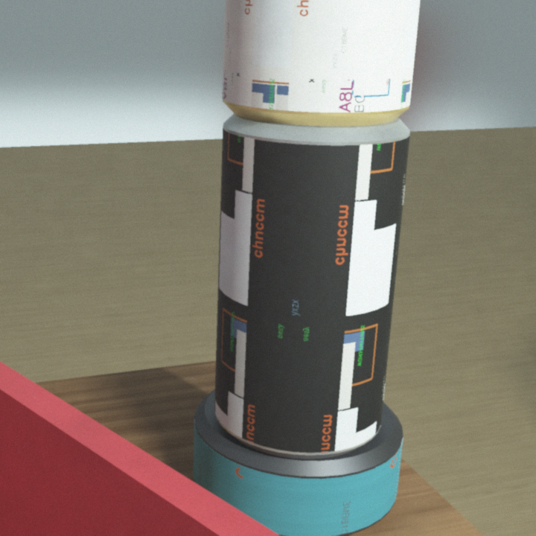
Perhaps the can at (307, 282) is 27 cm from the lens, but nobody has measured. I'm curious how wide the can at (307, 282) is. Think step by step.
Distance: about 30.4 cm
Endpoints: (218, 284), (394, 289)
Apparent size = sqrt((394 - 218)^2 + (289 - 284)^2) = 176 px
Focal length: about 840 px
Actual size = distance * apparent size / focal length = 30.4 * 176 / 840 = 6.4 cm
